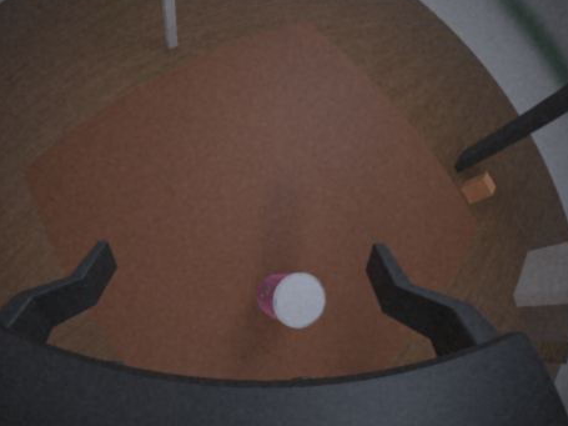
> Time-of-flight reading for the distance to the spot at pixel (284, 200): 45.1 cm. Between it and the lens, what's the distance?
I'll go with the given 45.1 cm.
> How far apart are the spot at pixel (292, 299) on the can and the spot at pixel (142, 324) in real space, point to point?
I get 24.2 cm.
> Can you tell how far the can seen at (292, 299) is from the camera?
29.2 cm.
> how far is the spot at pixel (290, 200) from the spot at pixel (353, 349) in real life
29 cm
